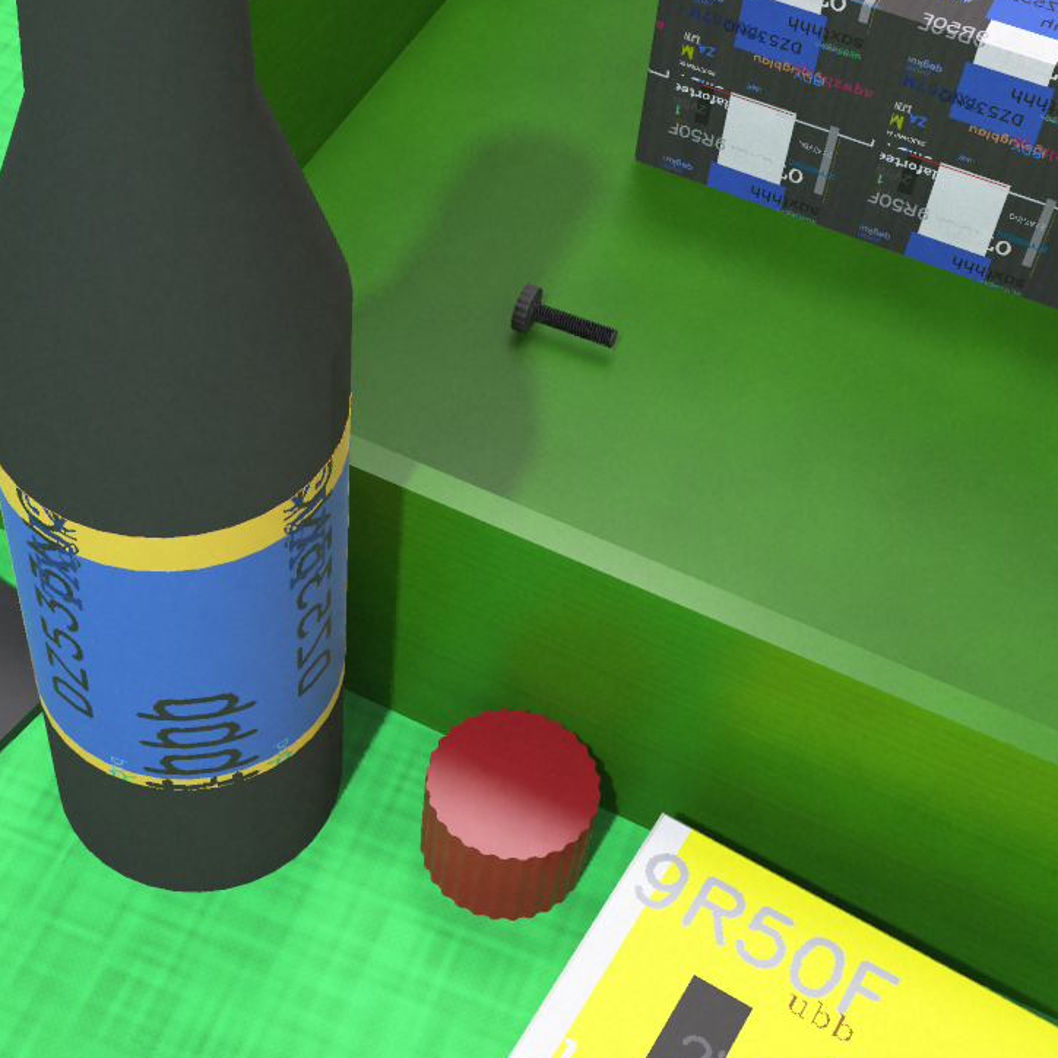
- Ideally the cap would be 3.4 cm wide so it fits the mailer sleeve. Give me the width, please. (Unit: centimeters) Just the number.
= 3.3
